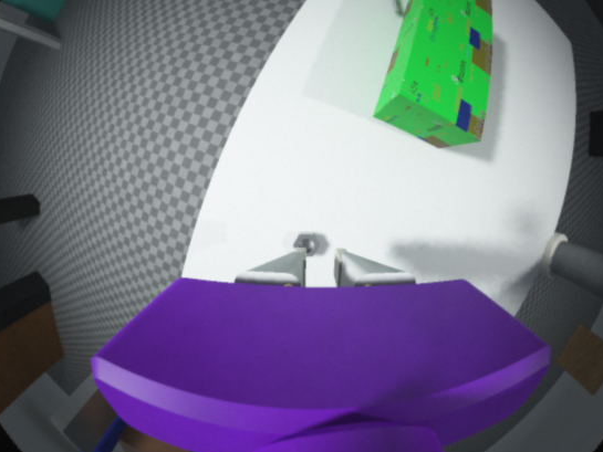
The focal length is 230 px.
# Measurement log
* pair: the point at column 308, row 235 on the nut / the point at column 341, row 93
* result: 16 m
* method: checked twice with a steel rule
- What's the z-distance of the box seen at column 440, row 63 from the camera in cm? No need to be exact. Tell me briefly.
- That's 14 centimeters.
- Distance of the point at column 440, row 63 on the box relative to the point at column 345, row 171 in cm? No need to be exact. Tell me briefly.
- Roughly 15 centimeters in a straight line.
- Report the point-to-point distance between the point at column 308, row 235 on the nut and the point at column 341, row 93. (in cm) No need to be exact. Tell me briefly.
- Roughly 16 centimeters. The 16 m figure must have the wrong number or unit.
